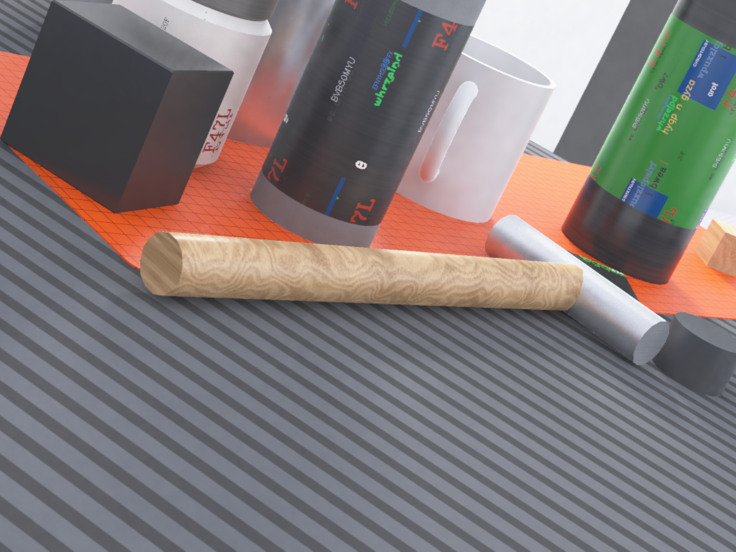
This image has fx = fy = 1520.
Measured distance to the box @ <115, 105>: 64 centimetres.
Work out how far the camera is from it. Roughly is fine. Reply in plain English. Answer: The camera is 64 centimetres from the box @ <115, 105>.
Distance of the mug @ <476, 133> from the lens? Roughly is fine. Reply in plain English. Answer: 86 centimetres.
